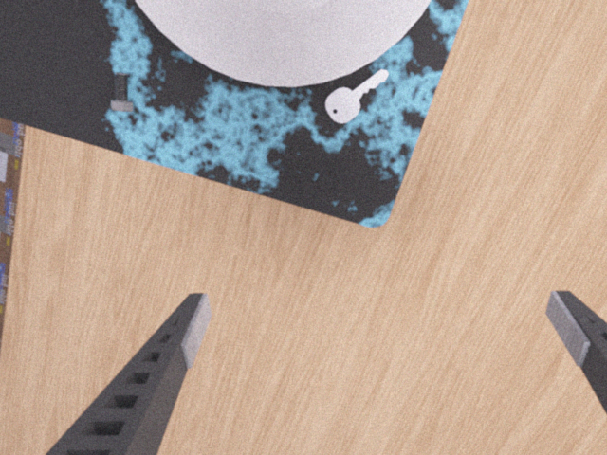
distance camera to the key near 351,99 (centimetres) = 37
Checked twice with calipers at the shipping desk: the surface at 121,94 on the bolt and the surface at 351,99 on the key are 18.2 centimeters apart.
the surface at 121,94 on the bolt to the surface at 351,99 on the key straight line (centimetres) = 18.2
